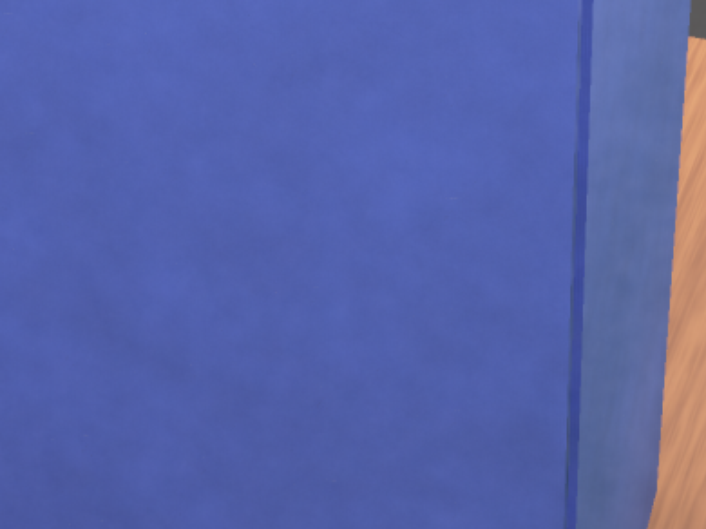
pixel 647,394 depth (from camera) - 40.1 inches
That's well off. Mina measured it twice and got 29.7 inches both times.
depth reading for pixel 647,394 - 29.7 inches
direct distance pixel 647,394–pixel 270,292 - 8.4 inches
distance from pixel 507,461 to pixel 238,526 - 3.8 inches
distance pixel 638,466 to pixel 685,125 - 11.6 inches
